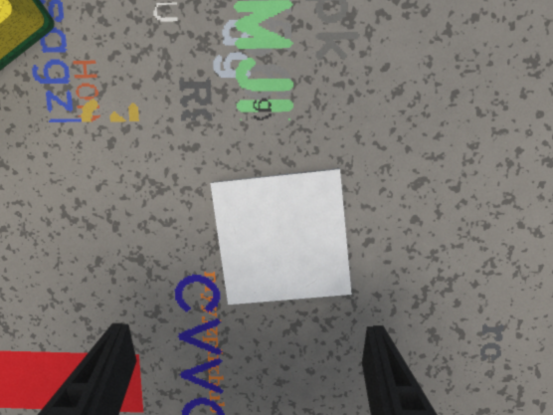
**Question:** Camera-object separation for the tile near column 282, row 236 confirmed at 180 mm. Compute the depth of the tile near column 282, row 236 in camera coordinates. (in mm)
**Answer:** 180

